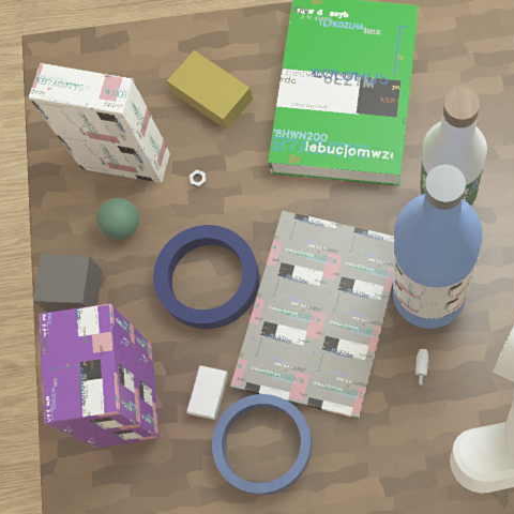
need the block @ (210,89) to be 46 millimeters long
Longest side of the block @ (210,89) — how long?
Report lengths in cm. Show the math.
Depth ~ 108.5 cm
Edge pixels: (178, 68), (241, 111)
Apparent size = sqrt((241 - 178)**2 + (111 - 68)**2) = 76 px
Focal length ~ 1010 px
Real size = depth * apparent size / focal length = 108.5 * 76 / 1010 = 8.2 cm
